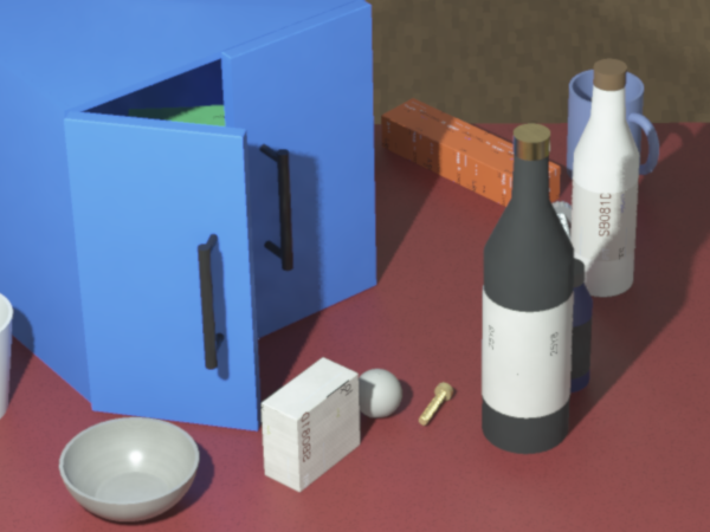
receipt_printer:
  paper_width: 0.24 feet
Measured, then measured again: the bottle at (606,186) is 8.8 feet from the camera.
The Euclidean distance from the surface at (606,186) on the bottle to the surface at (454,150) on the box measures 1 foot.
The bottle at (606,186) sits 8.8 feet from the camera.
